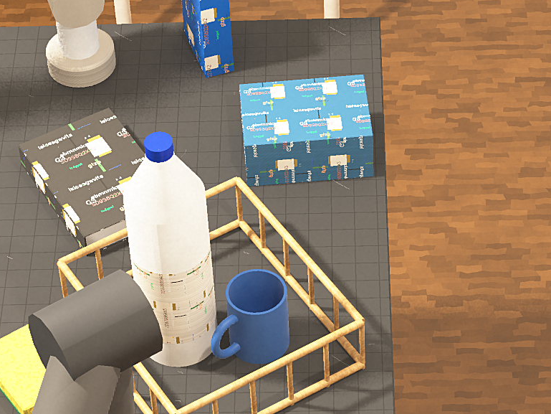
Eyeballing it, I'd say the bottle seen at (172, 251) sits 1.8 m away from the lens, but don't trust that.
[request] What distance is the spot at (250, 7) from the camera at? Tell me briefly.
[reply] Around 4.06 m.
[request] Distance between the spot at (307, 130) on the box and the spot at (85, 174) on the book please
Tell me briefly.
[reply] Straight line: 0.27 m.
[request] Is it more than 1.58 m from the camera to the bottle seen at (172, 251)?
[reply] Yes
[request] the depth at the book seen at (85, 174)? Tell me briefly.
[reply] 2.6 m from the camera.
